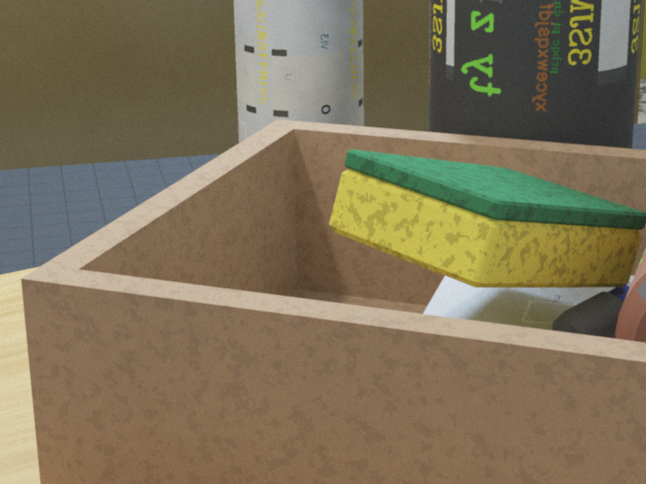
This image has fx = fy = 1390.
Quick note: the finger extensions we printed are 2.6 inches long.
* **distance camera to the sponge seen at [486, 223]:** 15.9 inches.
